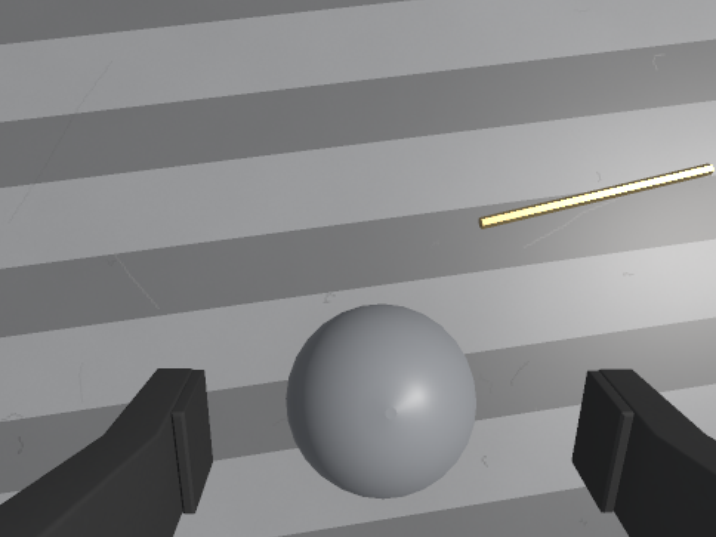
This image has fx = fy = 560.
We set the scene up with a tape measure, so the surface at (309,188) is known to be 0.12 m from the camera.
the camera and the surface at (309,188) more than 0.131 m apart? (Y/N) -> N
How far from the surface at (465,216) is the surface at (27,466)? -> about 0.104 m
